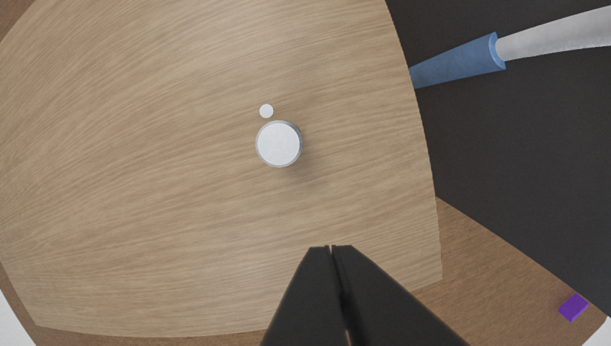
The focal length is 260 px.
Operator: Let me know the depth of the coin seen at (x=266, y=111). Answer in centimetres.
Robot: I'd estimate 46.5cm.
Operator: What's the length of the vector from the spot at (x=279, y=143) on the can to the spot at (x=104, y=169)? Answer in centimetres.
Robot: Roughly 44.4cm.
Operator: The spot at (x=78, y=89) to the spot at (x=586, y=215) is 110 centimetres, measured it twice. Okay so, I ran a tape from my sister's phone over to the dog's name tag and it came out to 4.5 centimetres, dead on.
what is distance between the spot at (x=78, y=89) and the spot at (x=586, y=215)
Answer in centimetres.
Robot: It's 110cm, as stated.
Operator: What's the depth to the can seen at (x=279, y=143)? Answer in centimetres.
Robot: The camera is 35.2cm from the can seen at (x=279, y=143).
